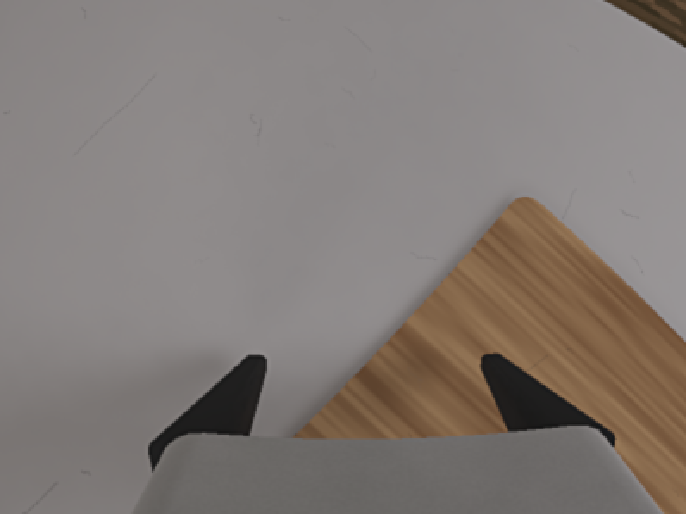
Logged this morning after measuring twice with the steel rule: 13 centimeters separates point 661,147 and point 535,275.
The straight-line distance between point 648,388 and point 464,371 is 10 centimeters.
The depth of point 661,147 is 27 centimeters.
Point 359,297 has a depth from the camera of 22 centimeters.
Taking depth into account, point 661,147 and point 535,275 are 13 centimeters apart.
